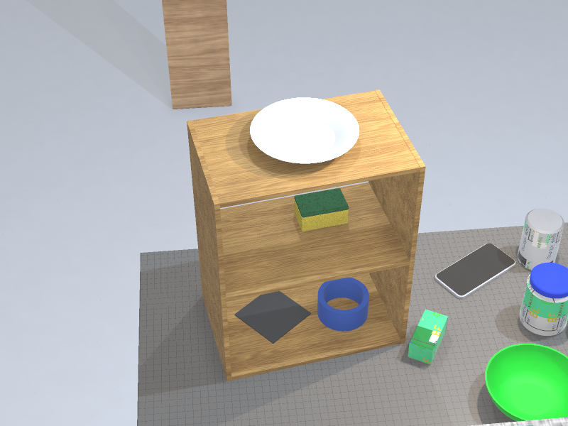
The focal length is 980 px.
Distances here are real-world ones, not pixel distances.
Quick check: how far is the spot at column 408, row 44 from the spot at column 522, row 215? approximately 1.15 meters
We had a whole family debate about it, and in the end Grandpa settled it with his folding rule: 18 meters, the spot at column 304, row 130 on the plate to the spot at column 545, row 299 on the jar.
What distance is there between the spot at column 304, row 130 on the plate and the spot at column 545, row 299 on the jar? About 0.55 meters, going by the photo. Is 18 meters a typo?
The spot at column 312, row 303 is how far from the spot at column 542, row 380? approximately 0.44 meters
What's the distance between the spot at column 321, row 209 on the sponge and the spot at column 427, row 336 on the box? approximately 0.31 meters
